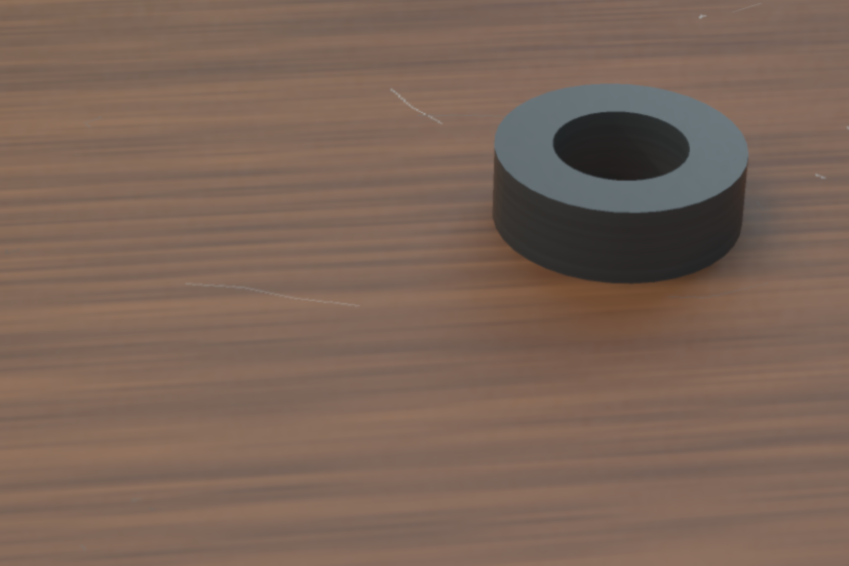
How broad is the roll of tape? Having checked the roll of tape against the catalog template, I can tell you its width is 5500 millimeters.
That 5500 millimeters doesn't fit this picture. I'd estimate 58 millimeters.
